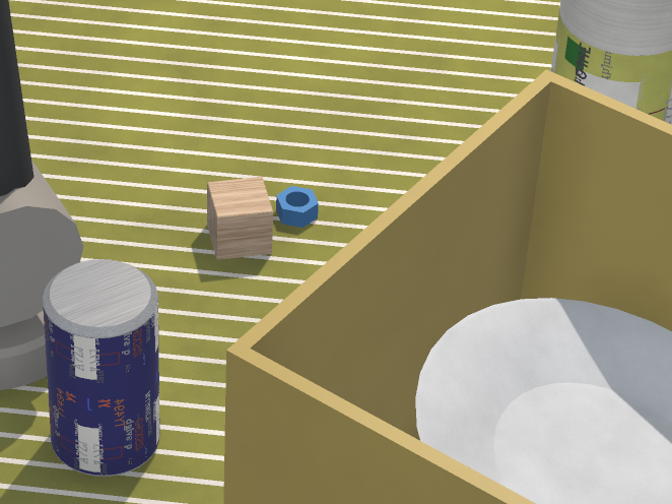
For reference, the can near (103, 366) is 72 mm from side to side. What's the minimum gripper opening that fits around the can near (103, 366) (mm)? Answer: 72
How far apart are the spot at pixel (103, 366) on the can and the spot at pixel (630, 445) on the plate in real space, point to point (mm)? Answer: 336
